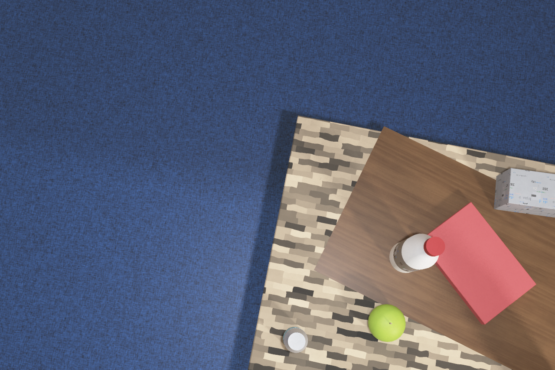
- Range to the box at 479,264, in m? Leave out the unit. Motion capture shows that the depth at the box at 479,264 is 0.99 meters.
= 0.99
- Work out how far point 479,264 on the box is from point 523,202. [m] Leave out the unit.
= 0.115
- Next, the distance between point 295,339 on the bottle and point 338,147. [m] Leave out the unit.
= 0.318
